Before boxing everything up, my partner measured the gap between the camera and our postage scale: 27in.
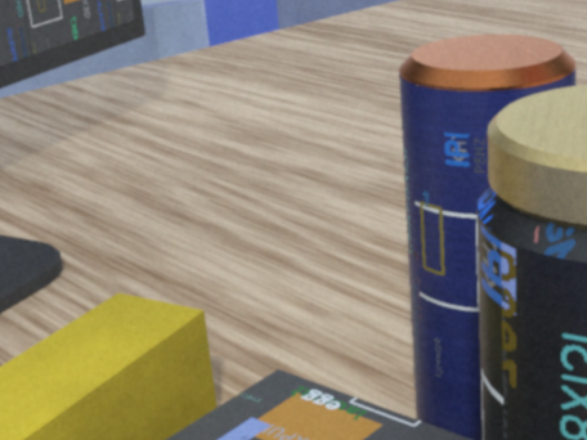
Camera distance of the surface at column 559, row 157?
8.4in
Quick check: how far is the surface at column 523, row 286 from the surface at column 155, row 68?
28.2in
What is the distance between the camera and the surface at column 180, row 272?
20.7in
